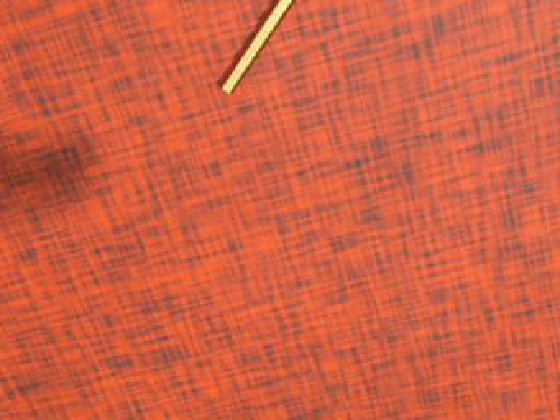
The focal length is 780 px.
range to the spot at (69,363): 15 inches
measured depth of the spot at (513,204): 13 inches
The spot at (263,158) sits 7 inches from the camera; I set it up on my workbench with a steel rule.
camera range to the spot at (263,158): 7 inches
